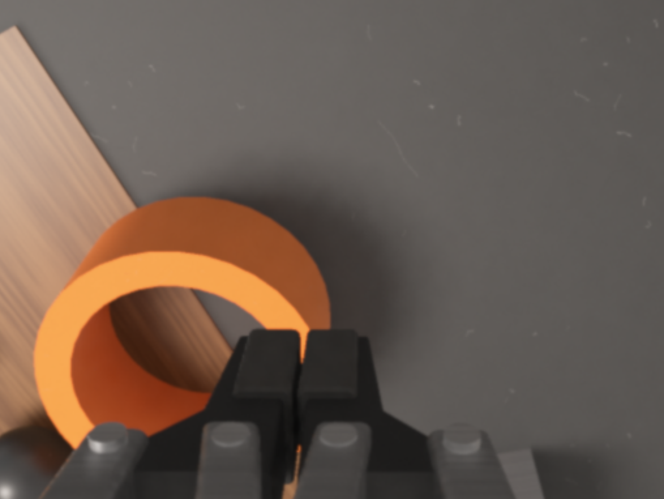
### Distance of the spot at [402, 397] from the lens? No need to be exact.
0.35 m

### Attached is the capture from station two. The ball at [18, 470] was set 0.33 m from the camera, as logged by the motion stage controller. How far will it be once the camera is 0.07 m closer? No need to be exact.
0.26 m

